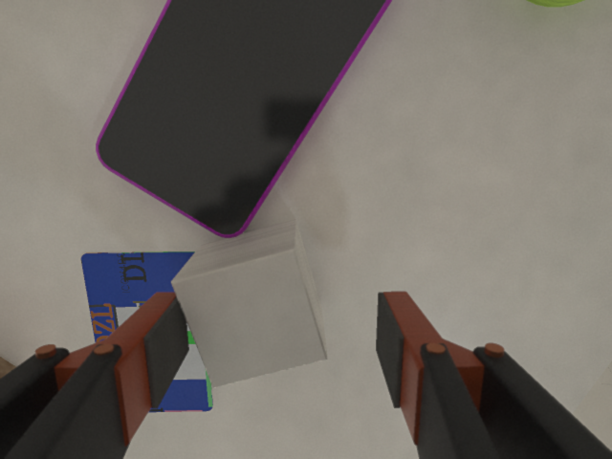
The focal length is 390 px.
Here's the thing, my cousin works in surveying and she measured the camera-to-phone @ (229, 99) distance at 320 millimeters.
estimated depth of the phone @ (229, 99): 320 millimeters
